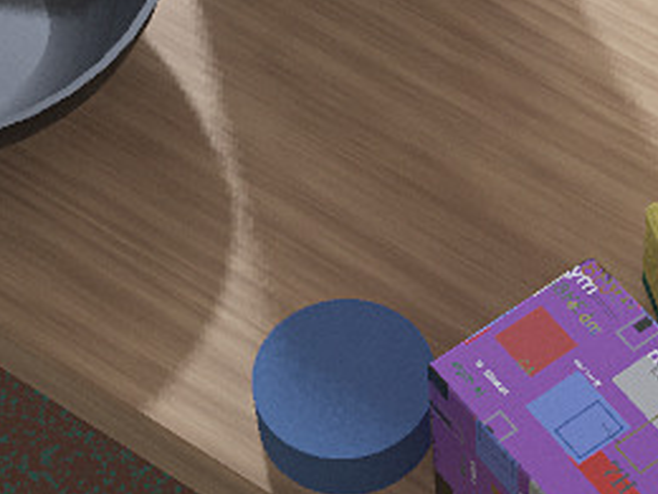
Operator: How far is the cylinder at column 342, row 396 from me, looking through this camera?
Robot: 31.7 in
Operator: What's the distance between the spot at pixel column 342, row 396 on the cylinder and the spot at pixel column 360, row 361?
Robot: 0.5 in
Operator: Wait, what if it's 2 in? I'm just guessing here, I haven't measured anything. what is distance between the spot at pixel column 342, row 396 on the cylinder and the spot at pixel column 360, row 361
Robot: 0.5 in
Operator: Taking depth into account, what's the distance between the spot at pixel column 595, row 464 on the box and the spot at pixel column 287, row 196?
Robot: 7.3 in
